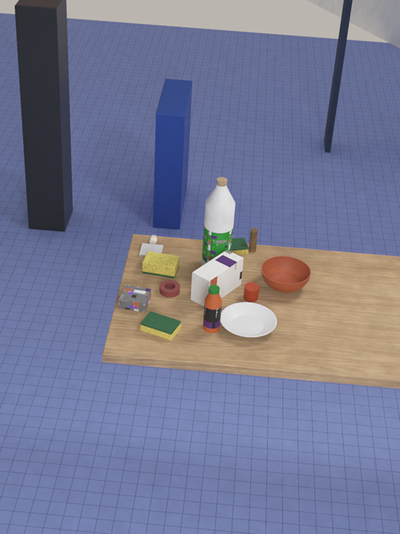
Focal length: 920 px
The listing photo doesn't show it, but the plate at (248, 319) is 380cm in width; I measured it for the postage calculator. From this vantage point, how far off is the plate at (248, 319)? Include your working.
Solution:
380cm can't be right, so I'll go by the picture.
Physical size ≈ 15.7 cm
Endpoints: (221, 319), (276, 319)
Apparent size = 276 - 221 = 55 px
Distance = focal length · physical size / apparent size = 920 · 15.7 / 55 = 262.6 cm
